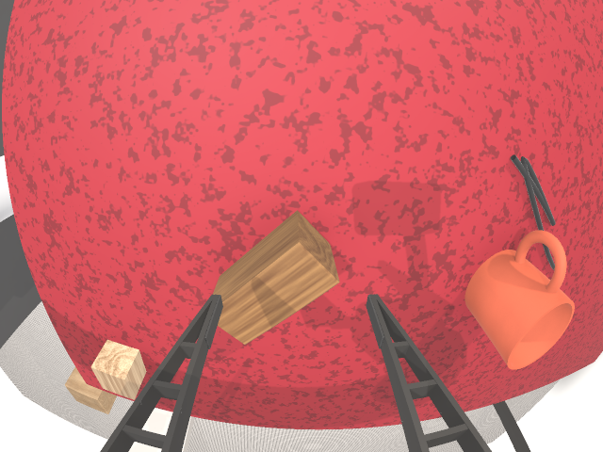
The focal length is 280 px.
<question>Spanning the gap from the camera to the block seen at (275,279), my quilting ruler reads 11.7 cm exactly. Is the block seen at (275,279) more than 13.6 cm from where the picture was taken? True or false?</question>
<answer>false</answer>
